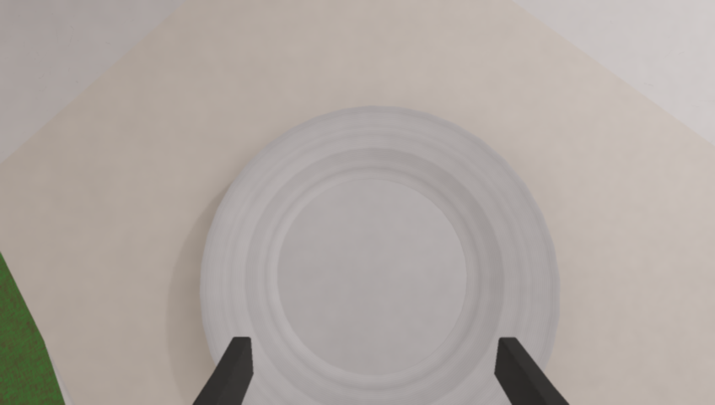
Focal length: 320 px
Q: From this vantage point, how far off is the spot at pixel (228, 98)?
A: 26.8 cm
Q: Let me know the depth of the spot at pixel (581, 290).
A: 19.9 cm
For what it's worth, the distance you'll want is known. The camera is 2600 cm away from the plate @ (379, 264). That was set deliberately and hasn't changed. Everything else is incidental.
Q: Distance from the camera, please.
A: 2600 cm can't be right. It looks like about 21.7 cm.
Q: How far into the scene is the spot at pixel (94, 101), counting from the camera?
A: 29 cm
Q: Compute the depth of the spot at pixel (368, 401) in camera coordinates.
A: 19.7 cm
